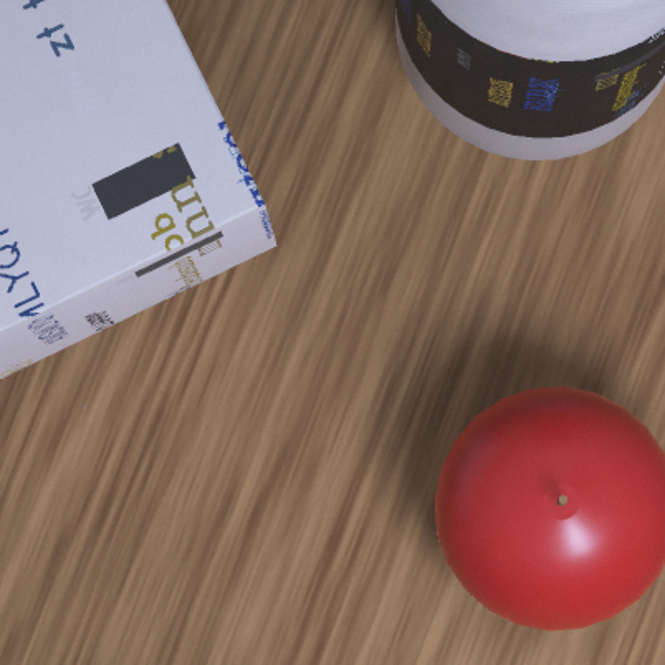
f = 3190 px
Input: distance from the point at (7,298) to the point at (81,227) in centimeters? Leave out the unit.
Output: 2.9
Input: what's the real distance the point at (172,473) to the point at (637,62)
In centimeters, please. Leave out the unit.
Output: 21
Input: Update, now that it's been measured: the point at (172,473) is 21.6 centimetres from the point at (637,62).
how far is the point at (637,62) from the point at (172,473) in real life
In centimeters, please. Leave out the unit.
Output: 21.6
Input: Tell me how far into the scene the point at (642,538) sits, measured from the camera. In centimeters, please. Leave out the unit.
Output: 93.6
